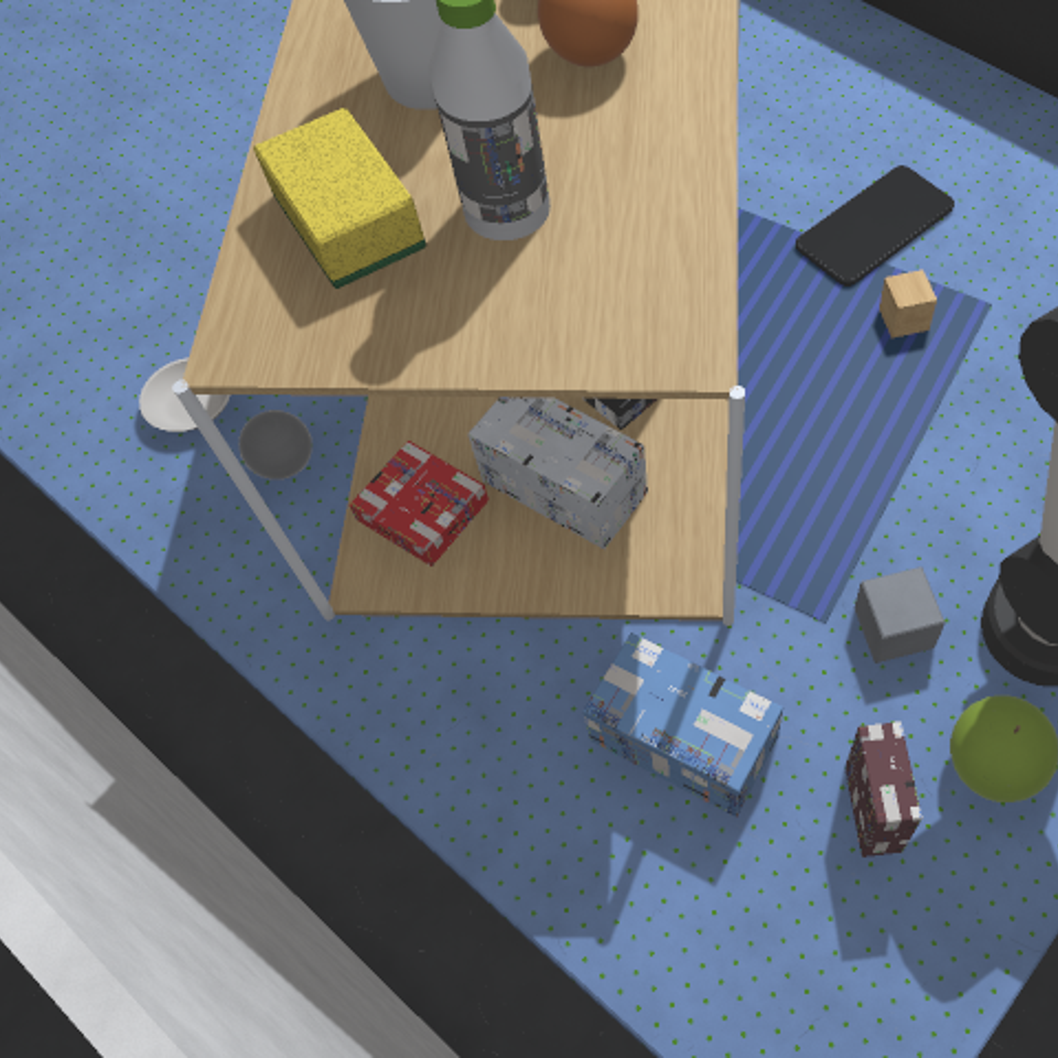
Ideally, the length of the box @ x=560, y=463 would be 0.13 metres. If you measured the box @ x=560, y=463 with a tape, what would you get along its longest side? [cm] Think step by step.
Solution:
Distance from the camera ≈ 94.0 cm
Endpoints: (482, 418), (636, 504)
Size in pixels = sqrt((636 - 482)^2 + (504 - 418)^2) = 176 px
Focal length ≈ 1170 px
Physical size = distance from the camera * size in pixels / focal length = 94.0 * 176 / 1170 = 14.1 cm
